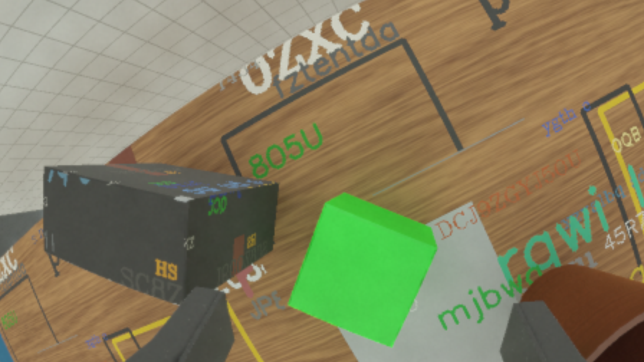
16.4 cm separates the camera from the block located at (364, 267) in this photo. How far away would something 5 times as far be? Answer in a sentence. Going by the figure you gave, it's 82 cm.
